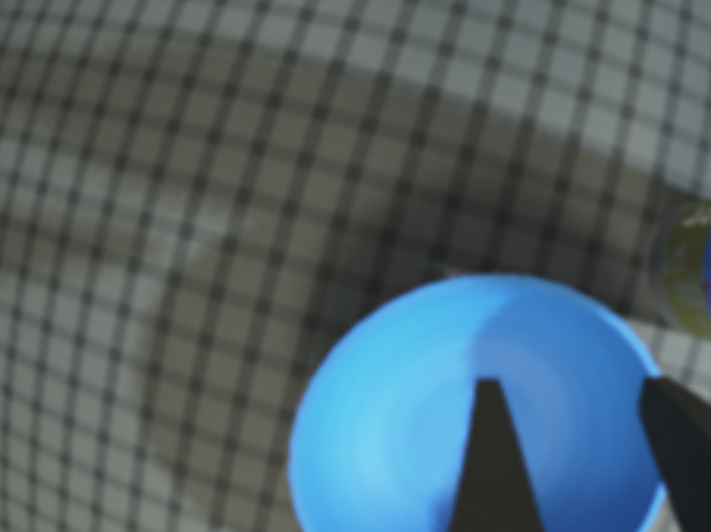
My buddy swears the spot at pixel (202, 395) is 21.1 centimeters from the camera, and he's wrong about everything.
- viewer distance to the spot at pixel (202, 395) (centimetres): 22.3
